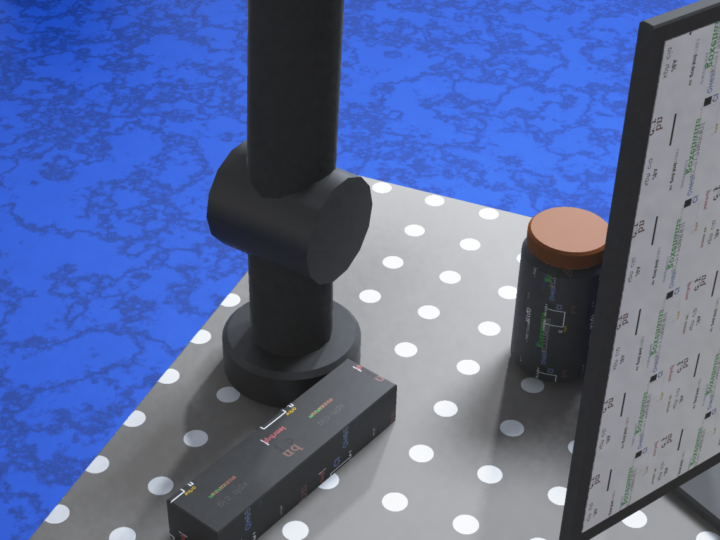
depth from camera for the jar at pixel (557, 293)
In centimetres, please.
97.9 cm.
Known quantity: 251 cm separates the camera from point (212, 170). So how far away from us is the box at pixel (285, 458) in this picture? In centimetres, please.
91.4 cm.
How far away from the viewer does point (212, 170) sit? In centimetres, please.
251 cm.
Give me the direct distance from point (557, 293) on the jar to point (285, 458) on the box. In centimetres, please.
23 cm.
